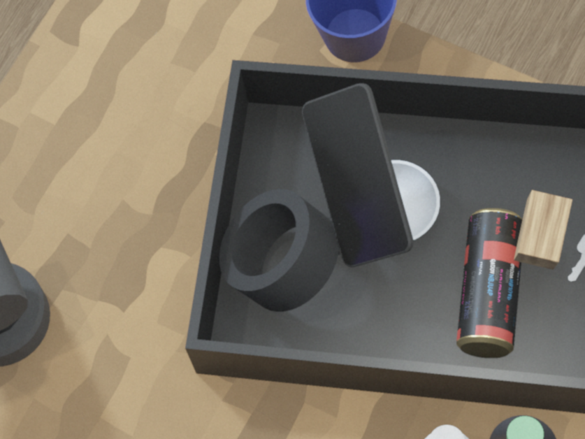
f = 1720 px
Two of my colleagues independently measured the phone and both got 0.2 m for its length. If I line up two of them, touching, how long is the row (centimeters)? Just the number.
40

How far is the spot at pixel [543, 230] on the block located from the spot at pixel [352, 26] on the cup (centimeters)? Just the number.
41

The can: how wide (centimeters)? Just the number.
6

